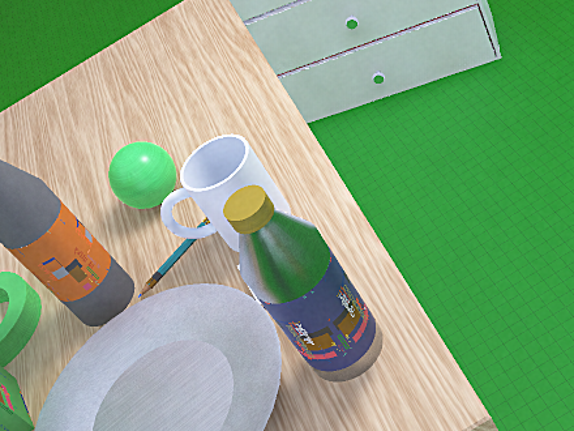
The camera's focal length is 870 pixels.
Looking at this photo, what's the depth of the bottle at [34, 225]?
721 millimetres

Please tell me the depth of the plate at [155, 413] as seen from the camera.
696 millimetres

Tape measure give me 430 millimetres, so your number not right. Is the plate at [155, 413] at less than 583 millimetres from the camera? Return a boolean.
True

